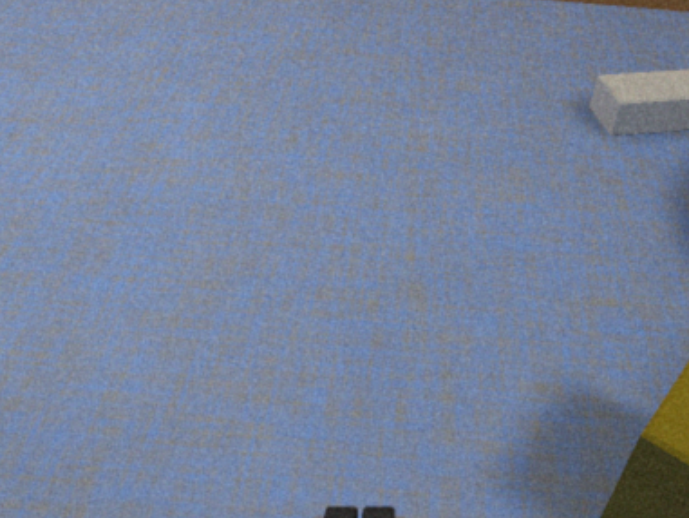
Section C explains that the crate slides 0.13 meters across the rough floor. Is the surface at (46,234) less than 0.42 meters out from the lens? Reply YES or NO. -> YES
